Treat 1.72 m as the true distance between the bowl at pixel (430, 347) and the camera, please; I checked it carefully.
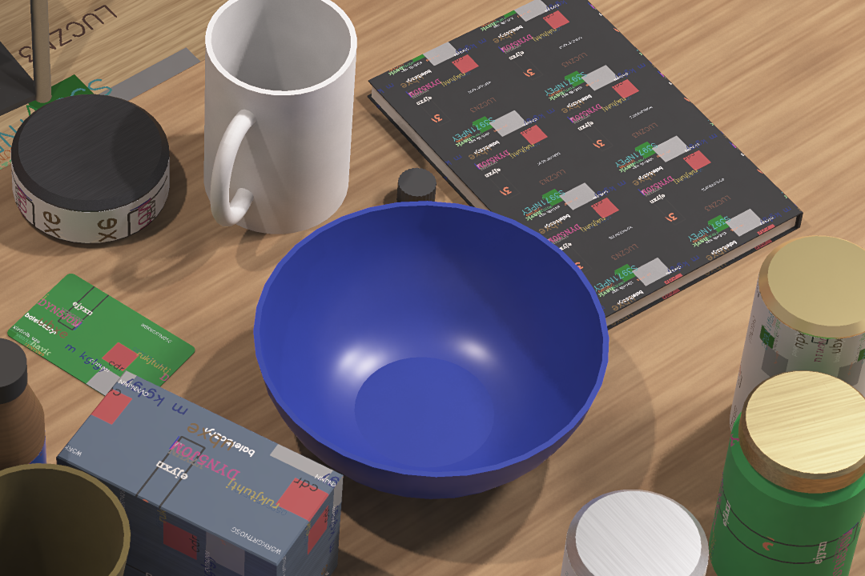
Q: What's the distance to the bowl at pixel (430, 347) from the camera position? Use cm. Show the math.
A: Depth = 172.0 cm (from the question)
So the depth is 172.0 cm.
